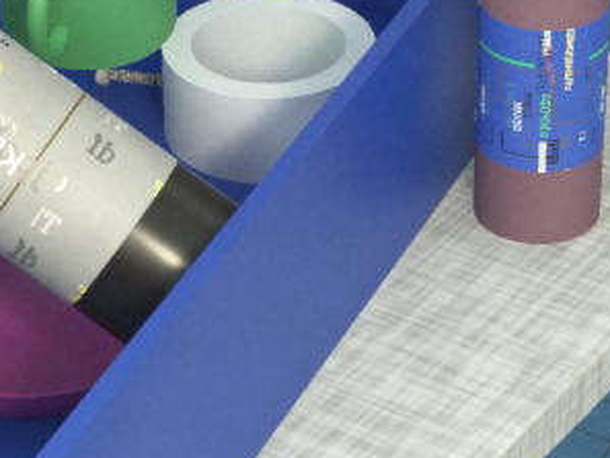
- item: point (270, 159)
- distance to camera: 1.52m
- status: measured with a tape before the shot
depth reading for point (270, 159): 1.52m.
